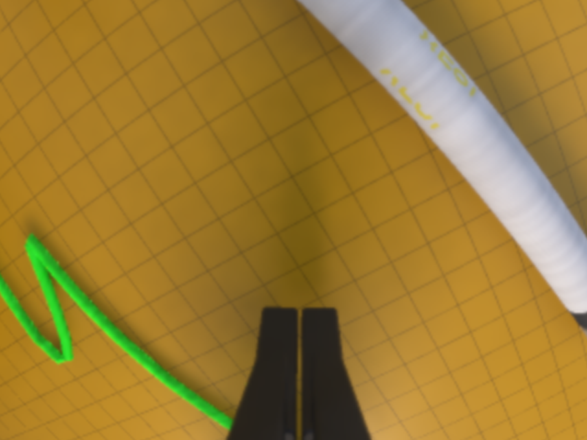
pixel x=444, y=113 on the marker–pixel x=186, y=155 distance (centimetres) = 5
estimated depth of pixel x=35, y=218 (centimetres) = 11
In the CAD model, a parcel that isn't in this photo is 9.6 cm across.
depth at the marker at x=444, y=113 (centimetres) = 8
